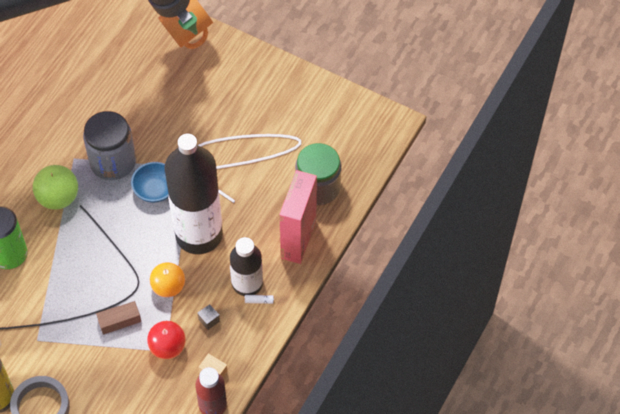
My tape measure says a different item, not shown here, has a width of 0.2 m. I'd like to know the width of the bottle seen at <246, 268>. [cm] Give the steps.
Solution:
Distance ≈ 251.3 cm
Endpoints: (231, 268), (261, 265)
Span in the image = √((261 − 231)² + (268 − 265)²) = 30 px
Focal length ≈ 1450 px
Physical span = distance × span in the image ÷ focal length = 251.3 × 30 ÷ 1450 = 5.2 cm
